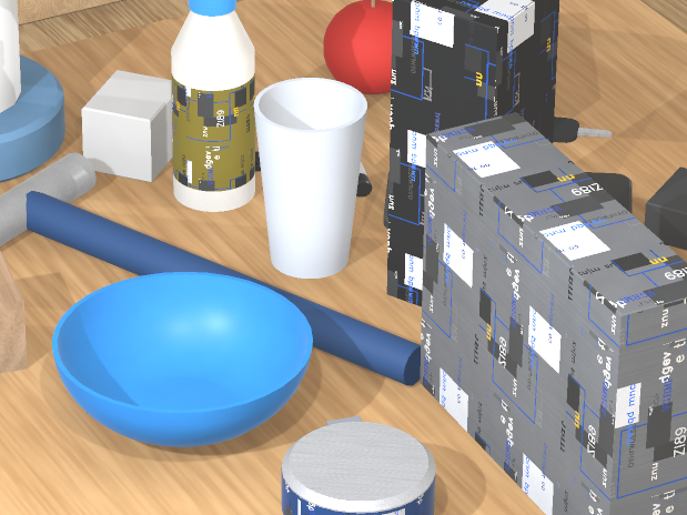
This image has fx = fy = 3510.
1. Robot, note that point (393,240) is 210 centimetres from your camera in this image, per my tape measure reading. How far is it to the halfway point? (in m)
1.05 m
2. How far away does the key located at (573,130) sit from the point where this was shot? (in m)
around 2.29 m
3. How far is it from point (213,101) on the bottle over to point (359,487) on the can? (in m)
around 0.36 m
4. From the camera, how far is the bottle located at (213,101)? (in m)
around 2.16 m
